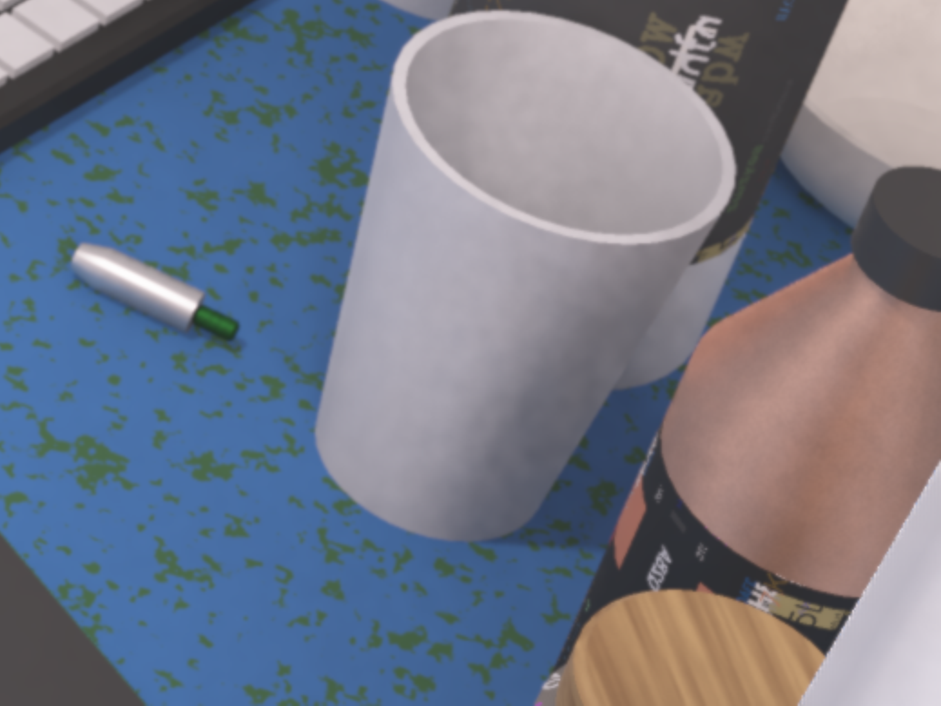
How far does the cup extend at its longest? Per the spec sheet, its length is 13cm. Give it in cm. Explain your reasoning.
True size ≈ 13.0 cm (as stated)
So the length is 13.0 cm.
